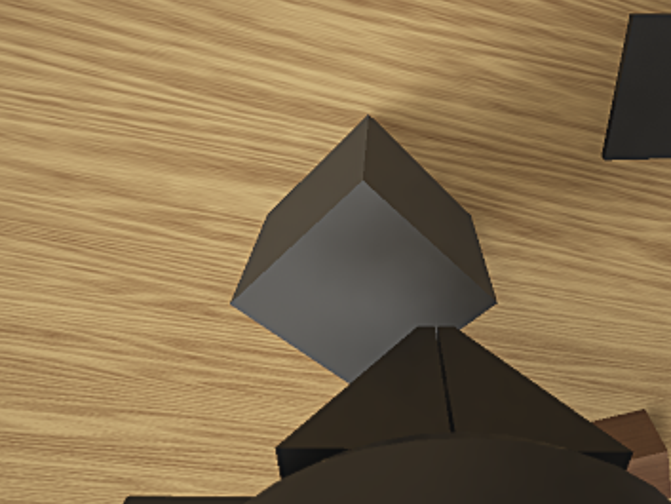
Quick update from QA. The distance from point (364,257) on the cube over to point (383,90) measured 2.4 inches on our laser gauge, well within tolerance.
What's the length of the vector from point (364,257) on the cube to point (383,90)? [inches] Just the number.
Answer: 2.4
